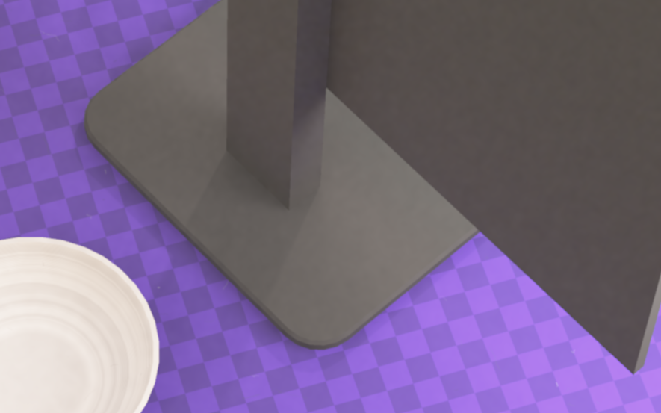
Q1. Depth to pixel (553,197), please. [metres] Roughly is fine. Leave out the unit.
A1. 1.6

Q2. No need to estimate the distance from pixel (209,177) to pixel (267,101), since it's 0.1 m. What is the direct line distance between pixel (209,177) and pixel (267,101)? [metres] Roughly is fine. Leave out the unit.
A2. 0.1

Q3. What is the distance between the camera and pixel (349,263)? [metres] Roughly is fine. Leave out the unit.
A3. 1.7

